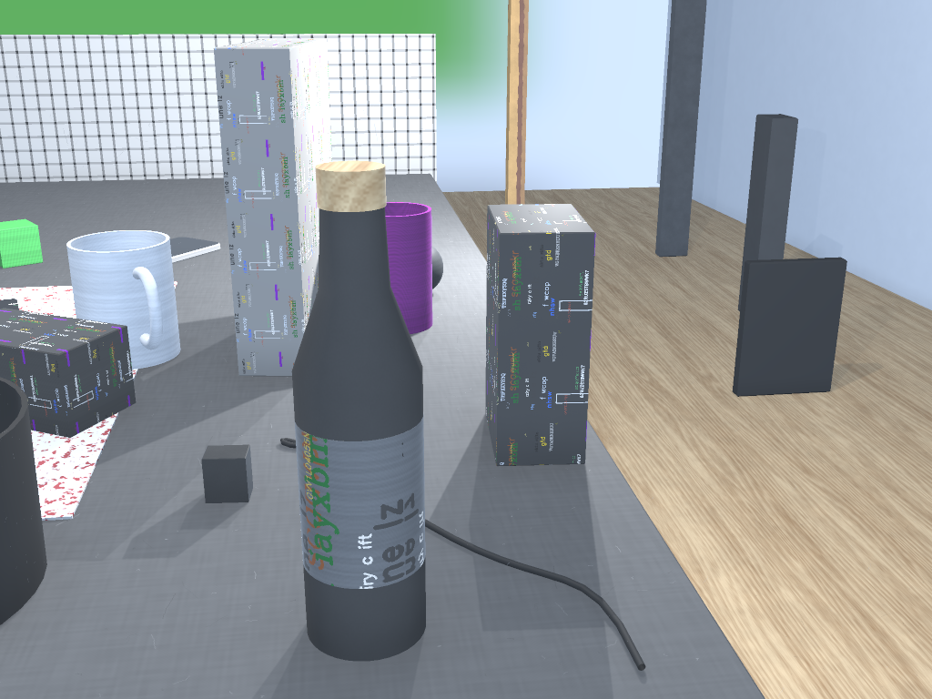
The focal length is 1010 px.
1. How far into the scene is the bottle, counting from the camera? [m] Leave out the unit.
0.442
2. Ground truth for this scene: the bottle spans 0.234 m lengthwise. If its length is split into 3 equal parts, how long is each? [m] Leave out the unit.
0.078
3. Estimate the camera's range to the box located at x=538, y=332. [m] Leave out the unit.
0.651
